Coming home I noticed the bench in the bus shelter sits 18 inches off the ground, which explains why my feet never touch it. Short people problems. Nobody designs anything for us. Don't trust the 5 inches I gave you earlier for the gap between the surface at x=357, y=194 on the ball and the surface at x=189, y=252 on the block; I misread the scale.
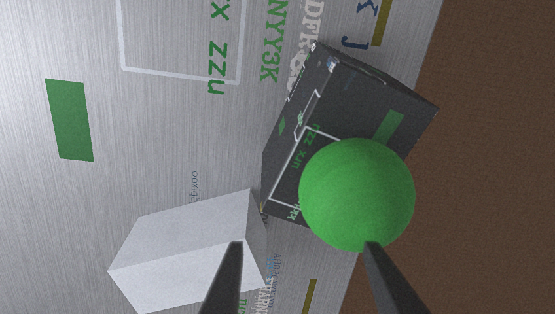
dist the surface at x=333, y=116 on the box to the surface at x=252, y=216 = 5 inches
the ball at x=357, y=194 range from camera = 5 inches
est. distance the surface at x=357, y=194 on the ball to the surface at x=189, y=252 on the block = 6 inches
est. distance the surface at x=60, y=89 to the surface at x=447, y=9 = 45 inches
